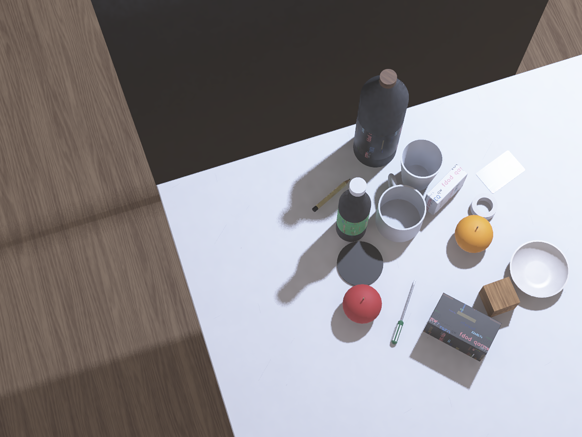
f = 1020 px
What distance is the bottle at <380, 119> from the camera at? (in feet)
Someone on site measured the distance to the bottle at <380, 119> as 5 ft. 5
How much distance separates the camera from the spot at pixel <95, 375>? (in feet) 7
